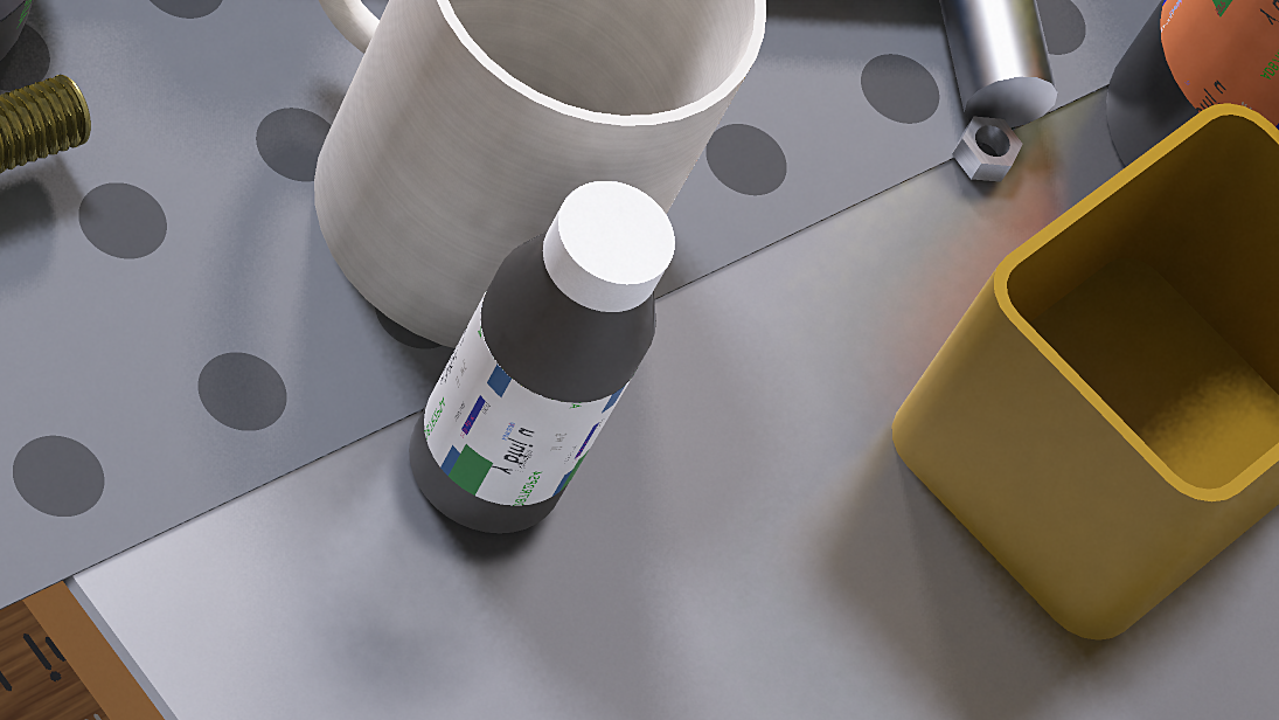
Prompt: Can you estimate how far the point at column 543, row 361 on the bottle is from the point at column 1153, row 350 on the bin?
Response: 0.23 metres.

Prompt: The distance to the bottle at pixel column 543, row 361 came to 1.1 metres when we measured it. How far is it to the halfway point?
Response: 0.55 metres.

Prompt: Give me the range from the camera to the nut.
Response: 1.26 metres.

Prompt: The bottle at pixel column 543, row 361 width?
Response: 0.04 metres.

